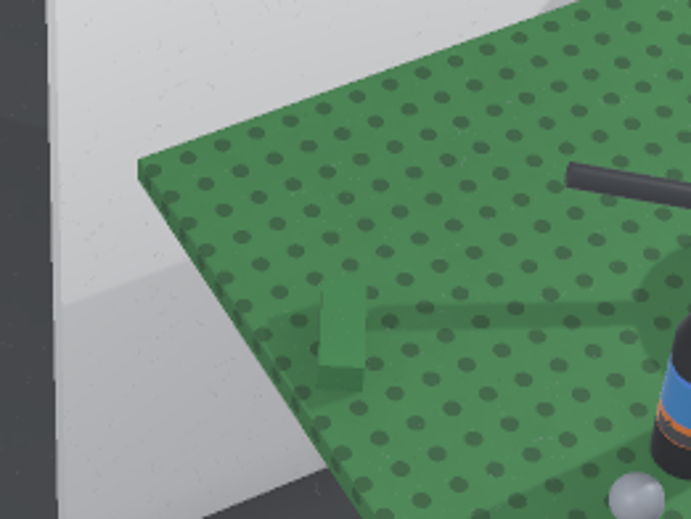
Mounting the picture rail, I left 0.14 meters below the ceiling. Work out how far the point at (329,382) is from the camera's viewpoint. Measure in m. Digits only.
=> 2.28
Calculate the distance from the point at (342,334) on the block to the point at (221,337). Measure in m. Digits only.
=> 0.68
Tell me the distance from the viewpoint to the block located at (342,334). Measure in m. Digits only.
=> 2.29
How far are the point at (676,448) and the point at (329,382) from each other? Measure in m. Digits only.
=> 0.28
